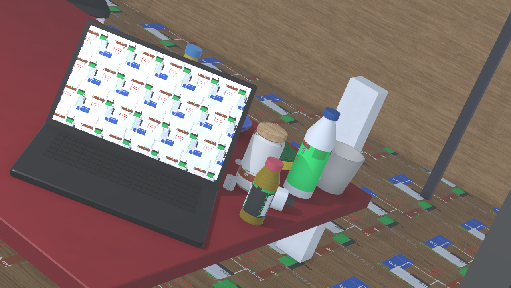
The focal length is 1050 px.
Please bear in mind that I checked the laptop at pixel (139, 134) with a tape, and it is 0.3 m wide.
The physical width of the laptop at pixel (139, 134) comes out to 0.3 m.
